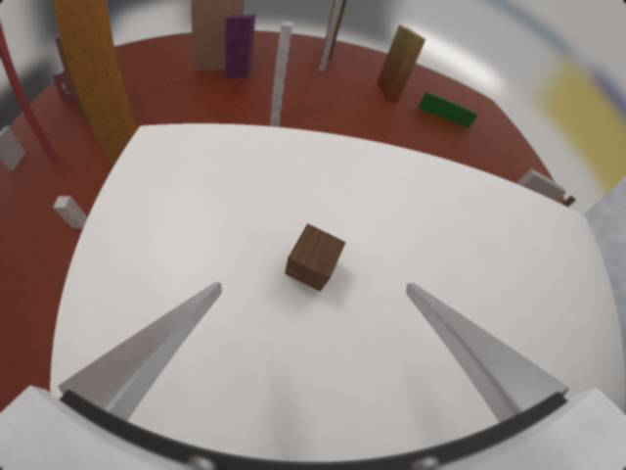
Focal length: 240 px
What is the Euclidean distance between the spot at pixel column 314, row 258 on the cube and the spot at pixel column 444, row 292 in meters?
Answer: 0.148 metres
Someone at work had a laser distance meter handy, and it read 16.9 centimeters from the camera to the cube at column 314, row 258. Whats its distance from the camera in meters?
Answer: 0.169 metres
